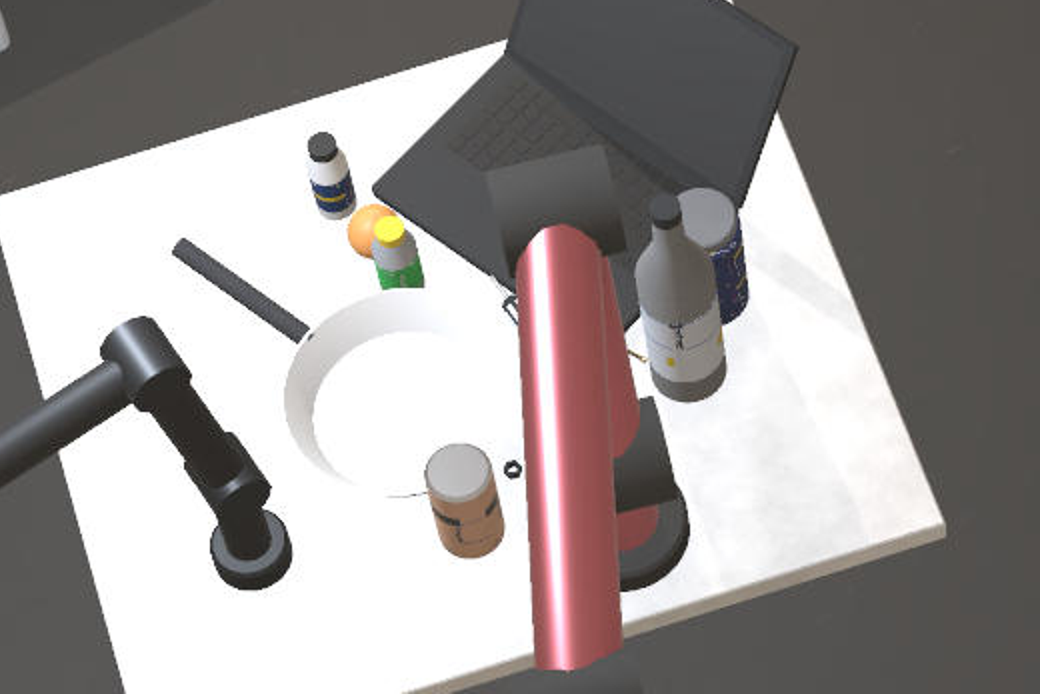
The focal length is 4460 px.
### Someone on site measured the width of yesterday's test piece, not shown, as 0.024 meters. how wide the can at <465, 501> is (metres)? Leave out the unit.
0.06

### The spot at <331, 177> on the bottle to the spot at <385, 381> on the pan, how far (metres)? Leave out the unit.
0.22

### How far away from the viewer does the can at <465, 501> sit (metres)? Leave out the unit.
4.27

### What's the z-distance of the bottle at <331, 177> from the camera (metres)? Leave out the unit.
4.54

